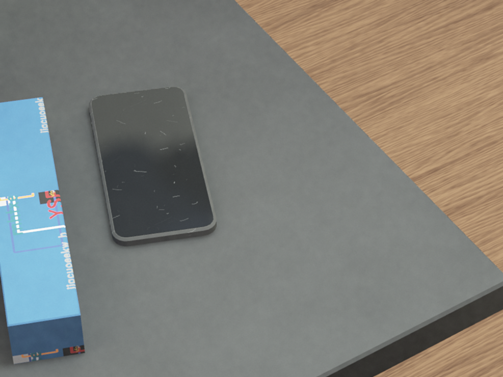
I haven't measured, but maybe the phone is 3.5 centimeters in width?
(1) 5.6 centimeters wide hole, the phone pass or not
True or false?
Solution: False
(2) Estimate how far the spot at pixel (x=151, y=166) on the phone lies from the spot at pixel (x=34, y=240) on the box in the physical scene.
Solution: Just about 12.3 centimeters.
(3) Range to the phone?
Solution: Around 117.6 centimeters.
